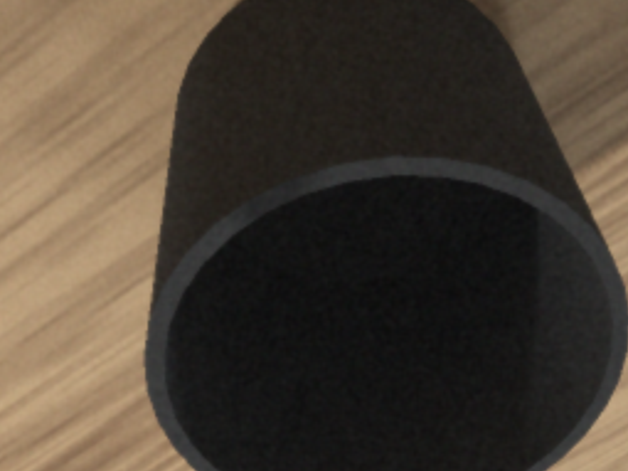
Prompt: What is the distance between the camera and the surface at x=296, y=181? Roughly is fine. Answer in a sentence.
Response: The z-distance from the camera to the surface at x=296, y=181 is 6 in.

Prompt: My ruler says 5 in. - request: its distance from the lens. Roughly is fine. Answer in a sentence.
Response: Seen from the camera, the surface at x=296, y=181 lies at a depth of 5 in.

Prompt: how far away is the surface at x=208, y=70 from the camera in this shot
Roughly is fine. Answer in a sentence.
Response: Seen from the camera, the surface at x=208, y=70 lies at a depth of 7 in.

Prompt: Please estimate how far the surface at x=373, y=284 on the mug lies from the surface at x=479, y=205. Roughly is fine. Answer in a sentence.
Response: From the surface at x=373, y=284 on the mug to the surface at x=479, y=205 it is 1 in.

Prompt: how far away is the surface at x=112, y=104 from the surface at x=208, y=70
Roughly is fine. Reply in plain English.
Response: Straight-line distance, the surface at x=208, y=70 to the surface at x=112, y=104: 1 in.

